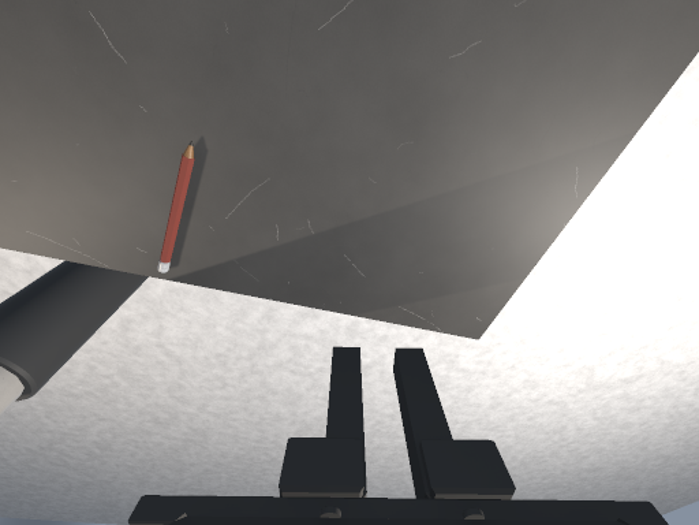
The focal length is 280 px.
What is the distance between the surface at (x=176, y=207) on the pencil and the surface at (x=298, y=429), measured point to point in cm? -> Around 213.2cm.
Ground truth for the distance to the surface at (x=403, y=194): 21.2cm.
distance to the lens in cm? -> 21.2cm.
